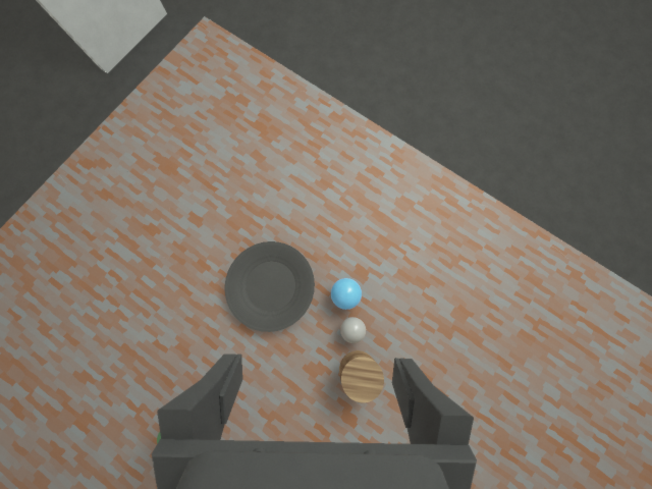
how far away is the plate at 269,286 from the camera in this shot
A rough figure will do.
19 inches

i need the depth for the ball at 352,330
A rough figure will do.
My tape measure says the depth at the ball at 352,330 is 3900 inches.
3900 inches can't be right. It looks like about 17 inches.

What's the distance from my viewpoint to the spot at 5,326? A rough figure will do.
19 inches

